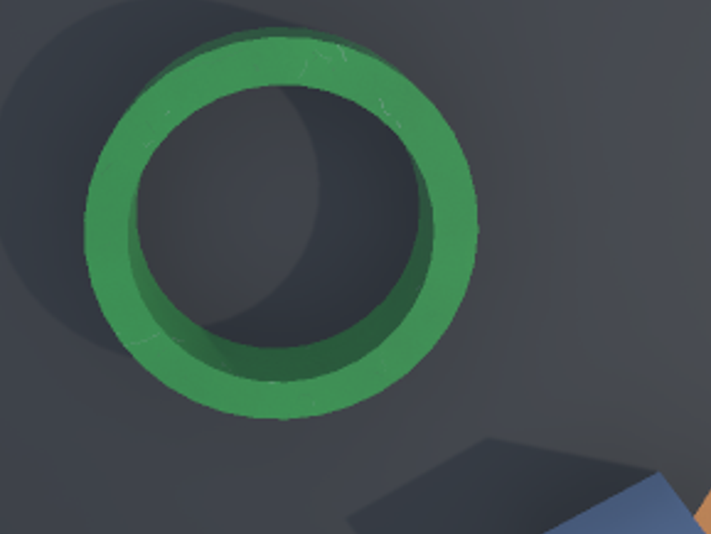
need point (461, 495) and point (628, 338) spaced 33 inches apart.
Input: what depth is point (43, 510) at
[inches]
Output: 12.3 inches.
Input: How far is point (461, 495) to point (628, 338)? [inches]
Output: 2.6 inches.
